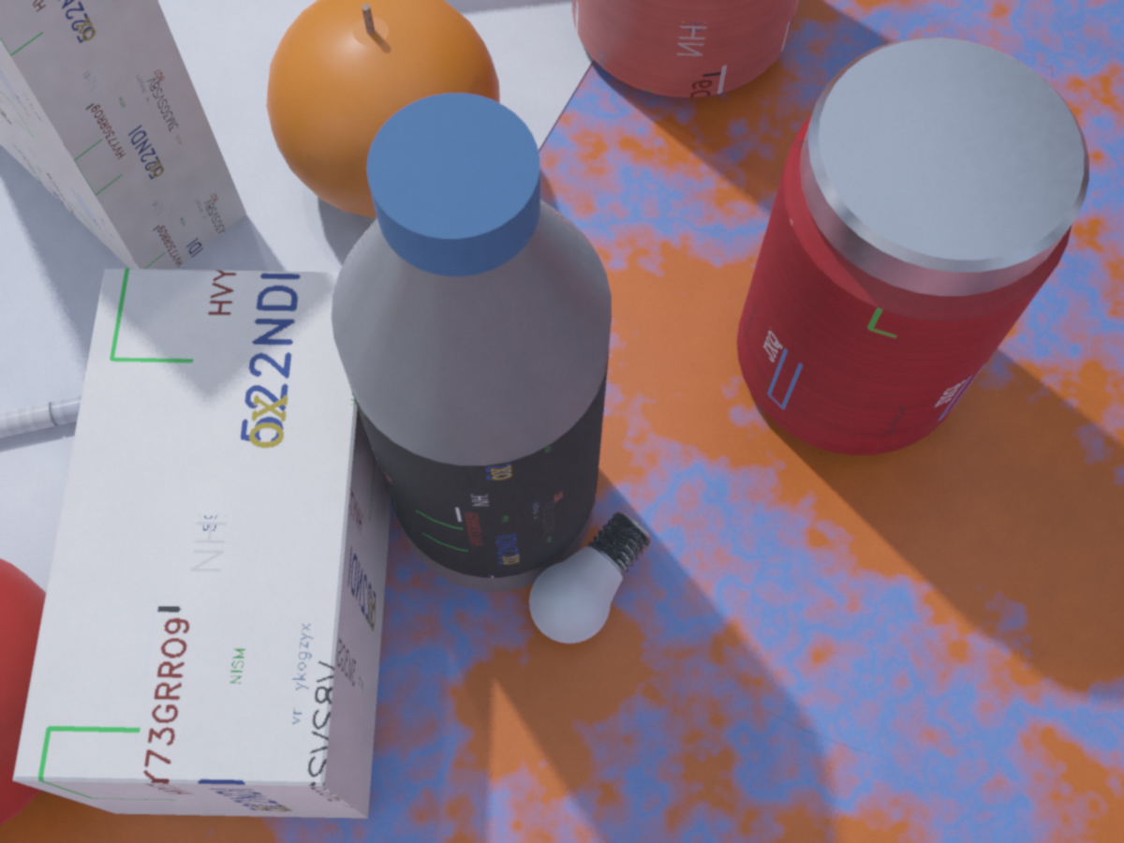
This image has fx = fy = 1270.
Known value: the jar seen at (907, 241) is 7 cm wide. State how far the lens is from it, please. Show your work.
Physical span ~ 7.0 cm (as stated)
Edge pixels: (782, 174), (1019, 316)
Apparent span = sqrt((1019 - 782)**2 + (316 - 174)**2) = 276 px
Distance = focal length * physical span / apparent span = 1270 * 7.0 / 276 = 32.2 cm
